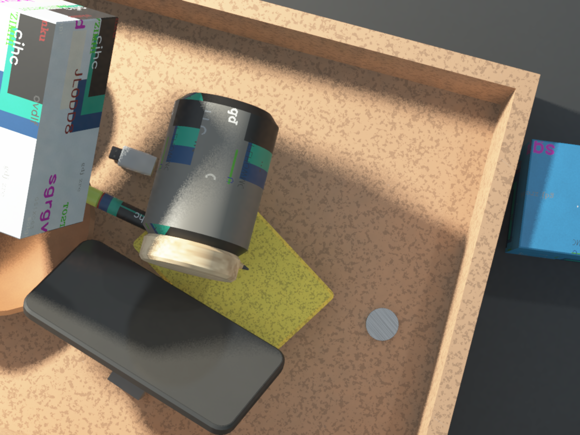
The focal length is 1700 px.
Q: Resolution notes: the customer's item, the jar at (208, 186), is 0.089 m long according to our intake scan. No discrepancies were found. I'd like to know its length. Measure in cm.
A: 8.9 cm
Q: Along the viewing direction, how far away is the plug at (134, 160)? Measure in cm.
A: 90.9 cm
